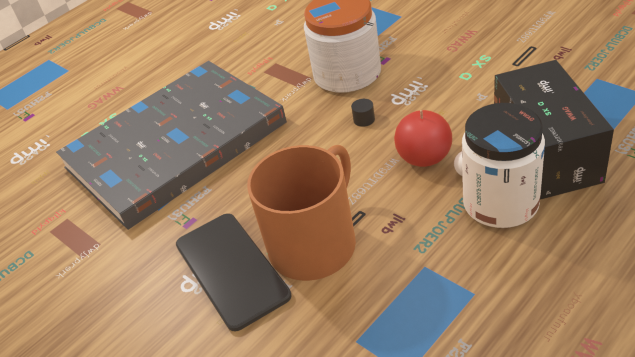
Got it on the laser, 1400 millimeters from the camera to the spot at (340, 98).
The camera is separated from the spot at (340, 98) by 1400 millimeters.
